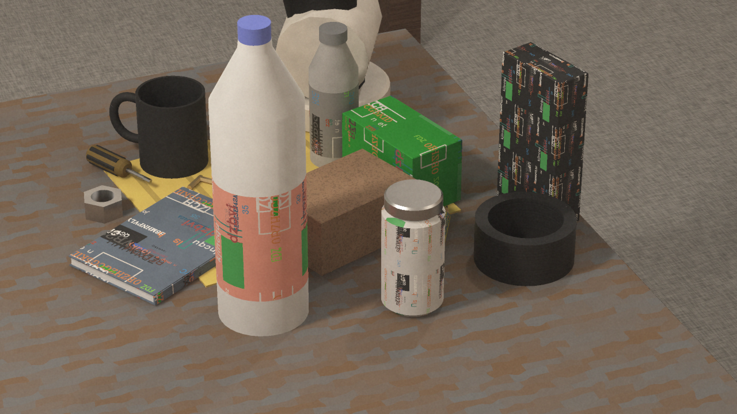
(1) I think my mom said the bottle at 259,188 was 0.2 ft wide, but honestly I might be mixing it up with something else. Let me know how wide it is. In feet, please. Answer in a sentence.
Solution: I'd estimate 0.3 ft.
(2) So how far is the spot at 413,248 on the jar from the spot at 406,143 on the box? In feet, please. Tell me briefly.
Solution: ~0.7 ft
